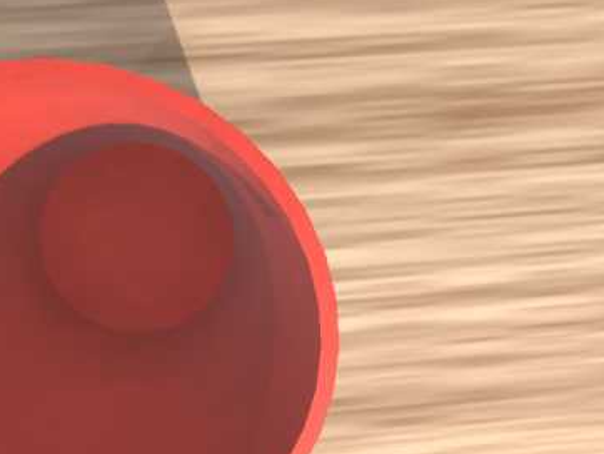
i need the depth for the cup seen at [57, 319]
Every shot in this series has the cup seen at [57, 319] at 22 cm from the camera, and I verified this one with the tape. 22 cm
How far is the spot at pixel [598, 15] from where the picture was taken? approx. 23.9 cm
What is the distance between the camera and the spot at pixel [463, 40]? approx. 23.7 cm
